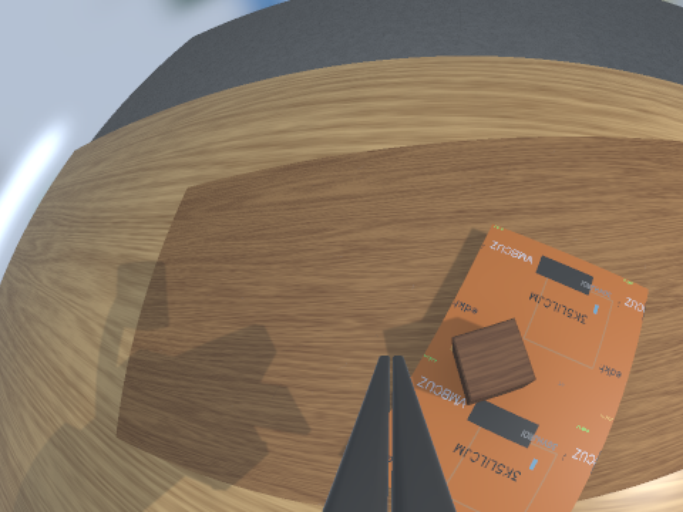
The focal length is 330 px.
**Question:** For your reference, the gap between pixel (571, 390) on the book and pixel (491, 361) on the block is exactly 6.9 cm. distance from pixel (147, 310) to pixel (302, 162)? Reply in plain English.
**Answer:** Straight line: 24.6 cm.

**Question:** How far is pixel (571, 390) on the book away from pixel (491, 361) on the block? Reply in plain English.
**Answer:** 6.9 cm

